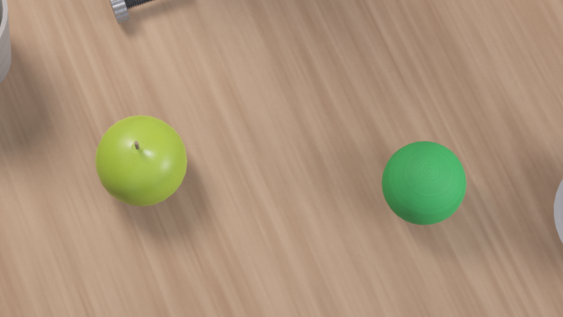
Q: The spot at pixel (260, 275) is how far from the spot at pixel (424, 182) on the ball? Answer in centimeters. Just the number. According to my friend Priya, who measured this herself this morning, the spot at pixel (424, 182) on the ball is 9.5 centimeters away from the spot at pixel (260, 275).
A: 9.5
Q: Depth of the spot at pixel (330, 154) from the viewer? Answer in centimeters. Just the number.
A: 61.9
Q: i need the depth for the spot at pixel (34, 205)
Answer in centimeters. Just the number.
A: 60.6
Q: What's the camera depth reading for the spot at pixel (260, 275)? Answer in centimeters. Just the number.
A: 59.8
